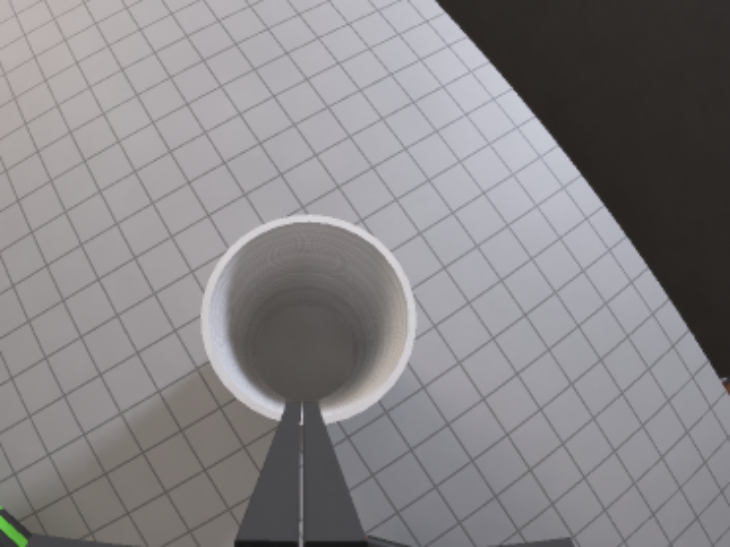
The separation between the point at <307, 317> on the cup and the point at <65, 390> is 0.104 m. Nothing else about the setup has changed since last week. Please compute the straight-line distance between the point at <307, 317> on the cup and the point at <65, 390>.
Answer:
0.104 m
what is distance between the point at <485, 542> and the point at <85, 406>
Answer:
approximately 0.169 m
